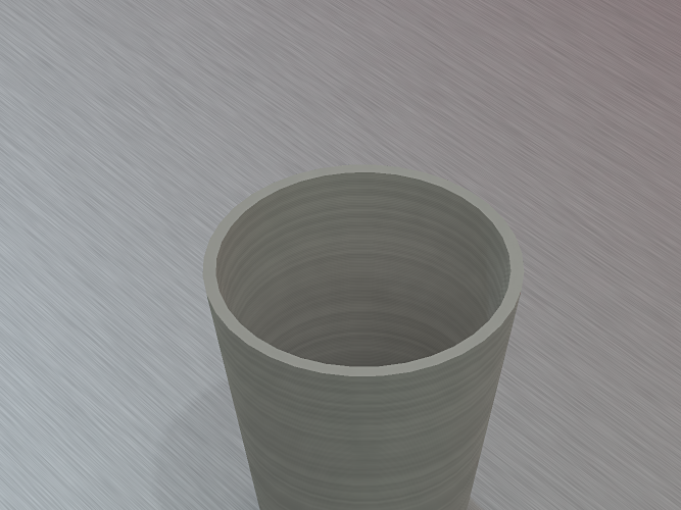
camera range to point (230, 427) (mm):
554
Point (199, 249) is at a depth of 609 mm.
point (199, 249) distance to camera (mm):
609
